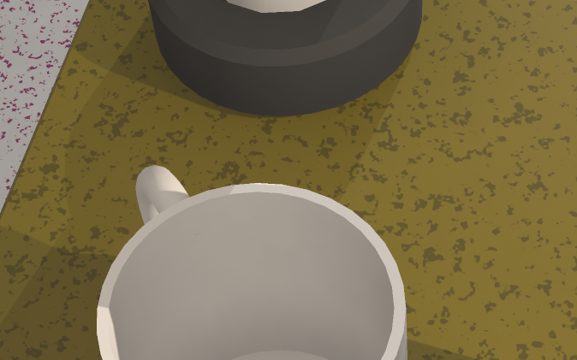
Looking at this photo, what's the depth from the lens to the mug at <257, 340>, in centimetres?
The depth is 50.6 centimeters.
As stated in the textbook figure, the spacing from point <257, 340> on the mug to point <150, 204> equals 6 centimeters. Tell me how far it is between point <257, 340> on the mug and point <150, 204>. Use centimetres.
The answer is 6 centimeters.
